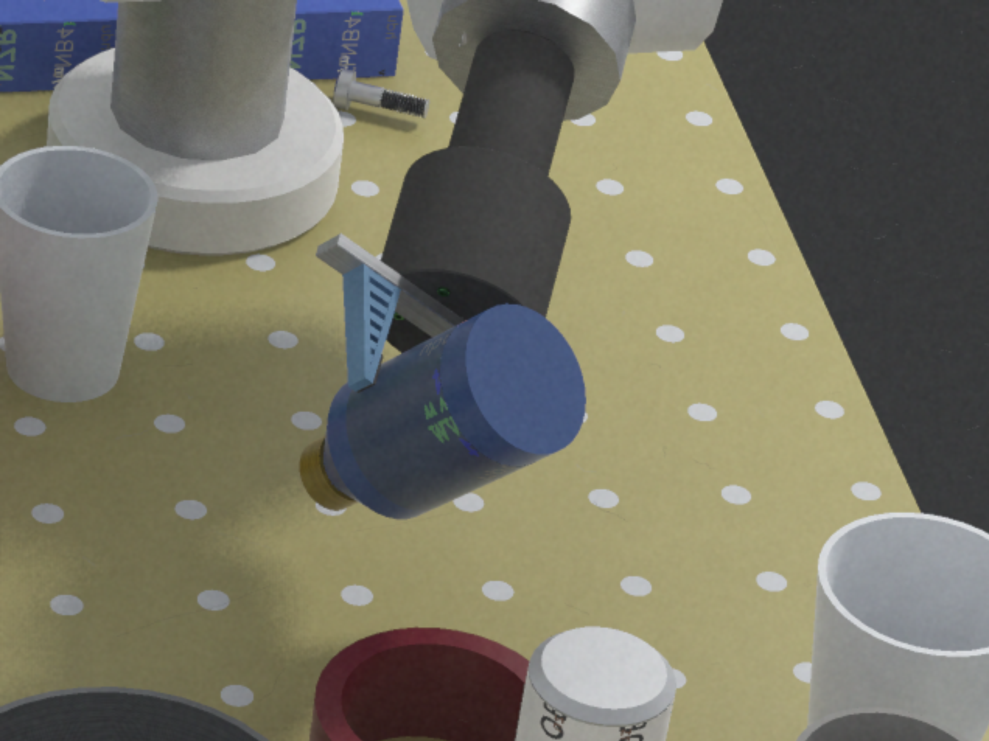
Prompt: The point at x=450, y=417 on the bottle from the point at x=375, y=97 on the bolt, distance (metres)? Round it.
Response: Around 0.4 meters, point to point.

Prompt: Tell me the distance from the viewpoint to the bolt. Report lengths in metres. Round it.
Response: The camera is 1.9 meters from the bolt.

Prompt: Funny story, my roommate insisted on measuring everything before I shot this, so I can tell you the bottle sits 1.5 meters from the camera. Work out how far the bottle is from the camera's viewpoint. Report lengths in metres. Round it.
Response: The depth is 1.5 meters.

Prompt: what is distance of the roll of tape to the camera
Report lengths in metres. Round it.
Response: 1.6 meters.

